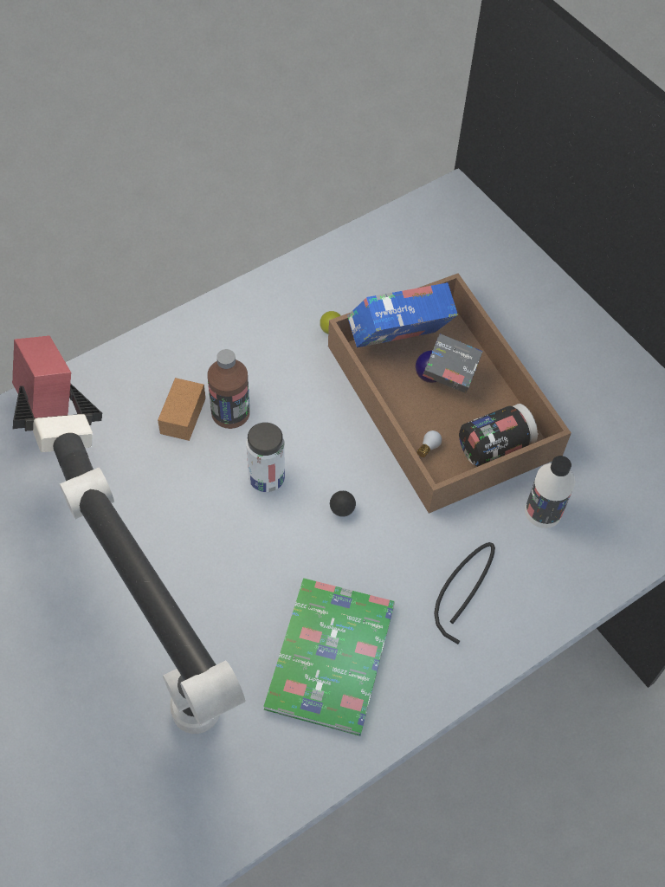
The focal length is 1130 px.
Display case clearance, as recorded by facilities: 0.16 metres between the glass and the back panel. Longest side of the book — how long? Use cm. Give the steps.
Depth ≈ 170.7 cm
Opposite edges: (311, 722), (347, 589)
Size in pixels = √((347 - 311)² + (722 - 589)²) = 138 px
True size = depth × size in pixels / focal length = 170.7 × 138 / 1130 = 20.8 cm
